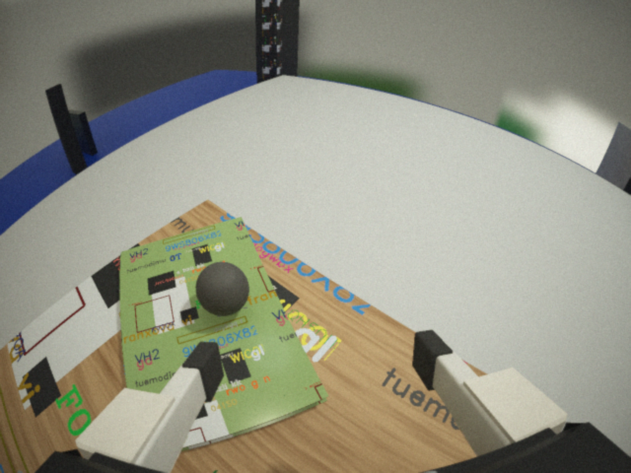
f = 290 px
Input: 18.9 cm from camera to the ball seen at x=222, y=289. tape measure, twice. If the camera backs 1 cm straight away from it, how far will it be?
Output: 19.9 cm
